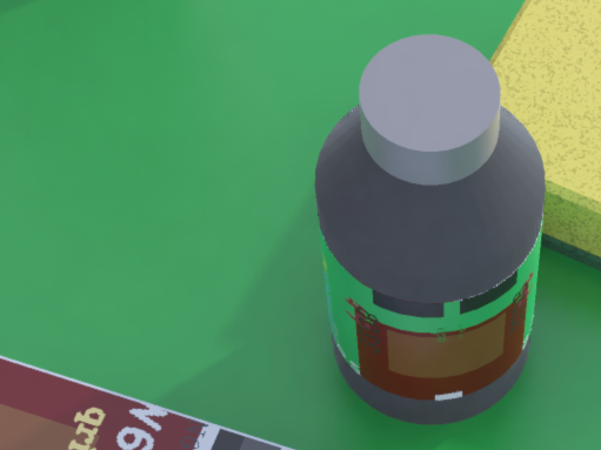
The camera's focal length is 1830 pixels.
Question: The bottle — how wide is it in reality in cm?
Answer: 5 cm.

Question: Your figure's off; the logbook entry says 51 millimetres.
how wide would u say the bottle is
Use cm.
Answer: 5.1 cm.

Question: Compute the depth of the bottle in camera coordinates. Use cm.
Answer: 40.8 cm.

